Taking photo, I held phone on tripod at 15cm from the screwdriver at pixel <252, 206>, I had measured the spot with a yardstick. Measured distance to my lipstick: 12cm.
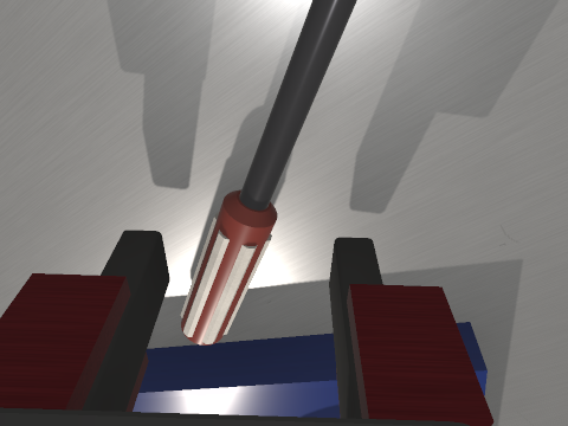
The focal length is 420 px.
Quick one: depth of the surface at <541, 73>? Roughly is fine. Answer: 13cm.
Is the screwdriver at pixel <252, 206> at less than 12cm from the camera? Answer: No.
